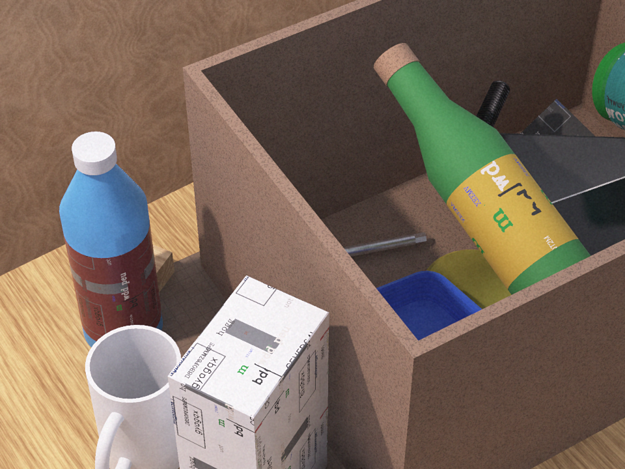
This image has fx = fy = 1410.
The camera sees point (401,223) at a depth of 1.2 meters.
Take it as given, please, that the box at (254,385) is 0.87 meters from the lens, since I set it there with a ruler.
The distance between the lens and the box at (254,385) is 0.87 meters.
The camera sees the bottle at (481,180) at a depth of 0.97 meters.
